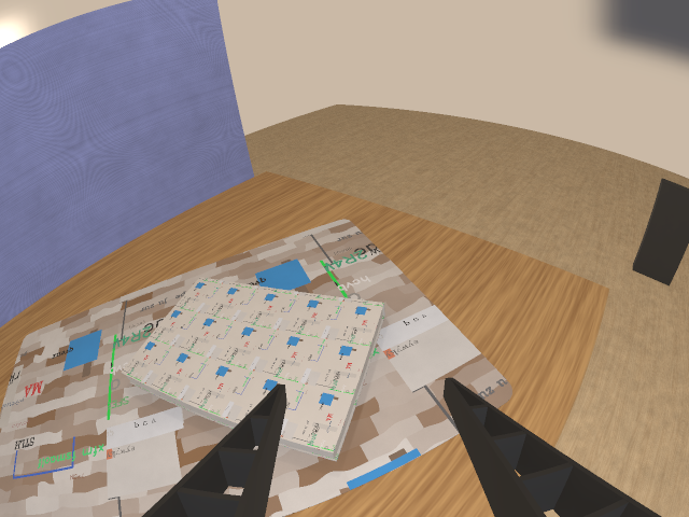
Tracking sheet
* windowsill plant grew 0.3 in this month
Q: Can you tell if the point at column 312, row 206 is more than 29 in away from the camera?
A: no
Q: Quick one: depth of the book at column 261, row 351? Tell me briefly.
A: Approximately 12.2 in.
